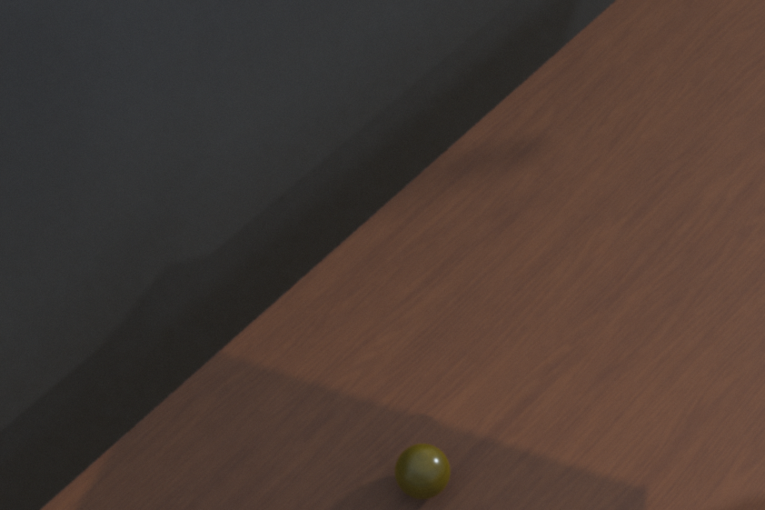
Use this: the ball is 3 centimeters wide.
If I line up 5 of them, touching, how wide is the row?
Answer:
15 centimeters
